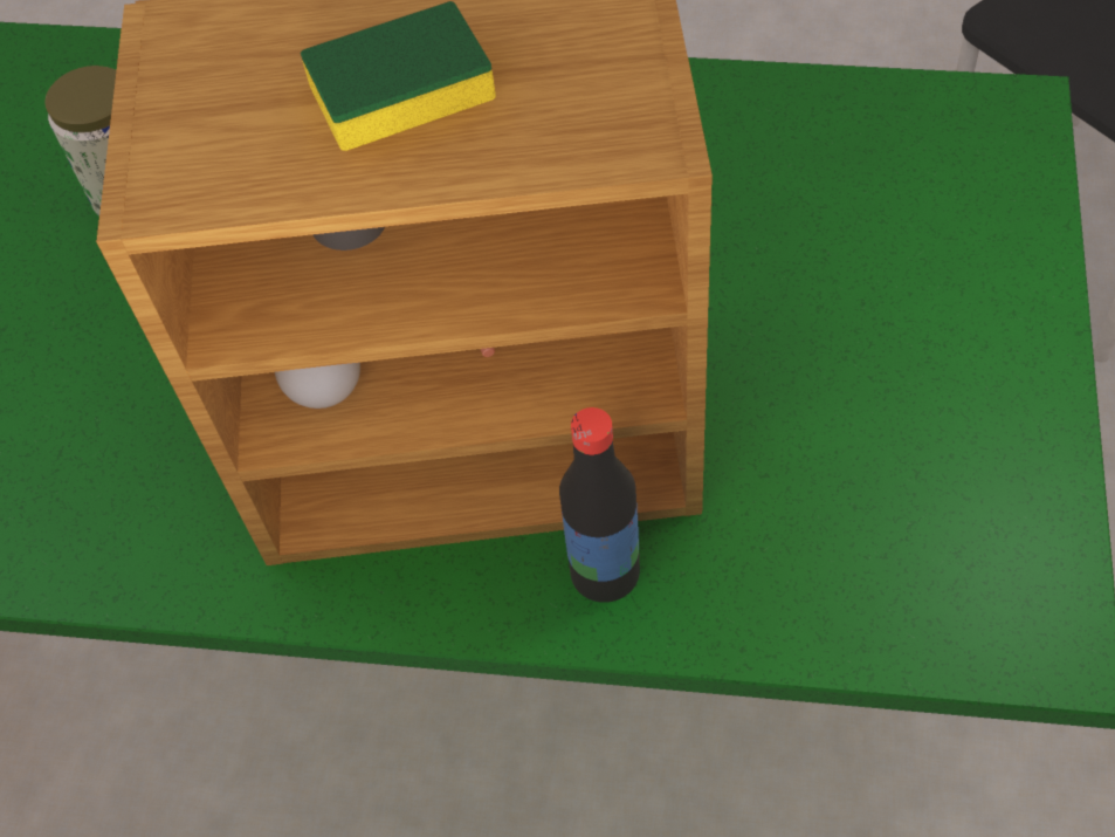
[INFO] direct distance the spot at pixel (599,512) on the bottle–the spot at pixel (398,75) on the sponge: 0.363 m
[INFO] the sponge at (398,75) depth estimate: 0.901 m
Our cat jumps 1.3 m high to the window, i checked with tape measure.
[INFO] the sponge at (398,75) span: 0.109 m
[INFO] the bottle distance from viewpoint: 1.081 m
